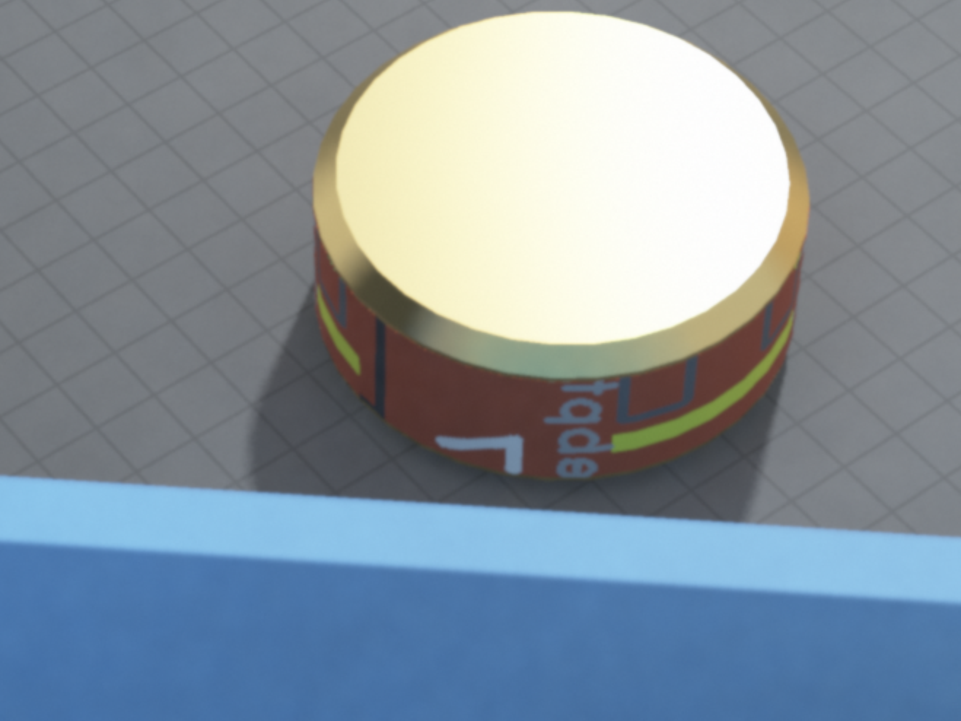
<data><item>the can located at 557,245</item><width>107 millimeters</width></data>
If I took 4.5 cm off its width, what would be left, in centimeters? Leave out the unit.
6.2
